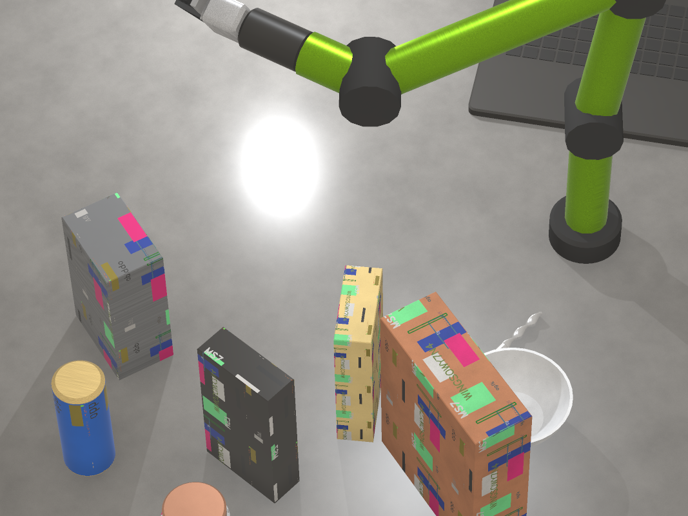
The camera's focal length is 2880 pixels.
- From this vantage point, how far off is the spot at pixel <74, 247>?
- around 292 cm
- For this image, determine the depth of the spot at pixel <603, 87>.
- around 287 cm
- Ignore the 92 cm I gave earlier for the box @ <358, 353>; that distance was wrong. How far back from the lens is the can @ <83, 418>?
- around 283 cm
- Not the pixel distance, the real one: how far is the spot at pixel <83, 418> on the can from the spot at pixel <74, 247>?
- around 19 cm
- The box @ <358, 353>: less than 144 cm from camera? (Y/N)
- N
